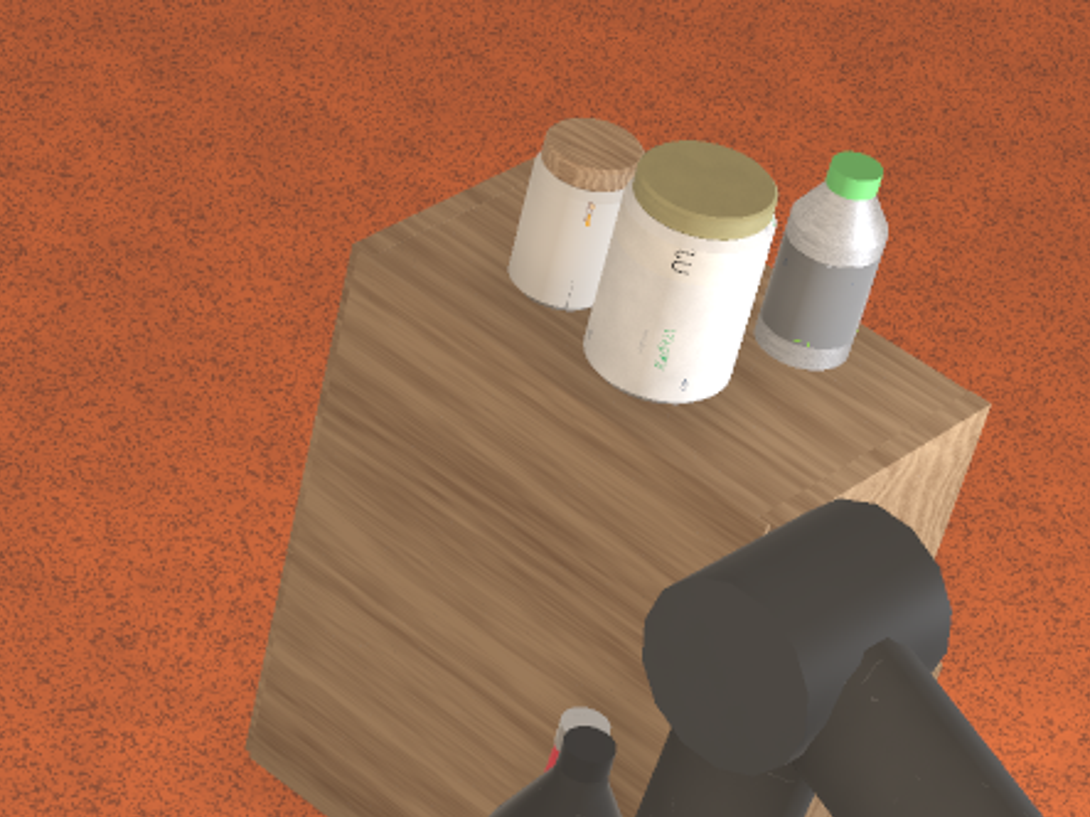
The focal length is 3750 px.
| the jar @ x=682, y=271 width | 0.09 m. |
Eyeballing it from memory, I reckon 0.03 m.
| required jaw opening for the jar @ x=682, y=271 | 0.09 m. |
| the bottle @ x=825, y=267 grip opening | 0.06 m. |
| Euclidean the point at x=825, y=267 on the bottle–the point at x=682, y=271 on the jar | 0.11 m. |
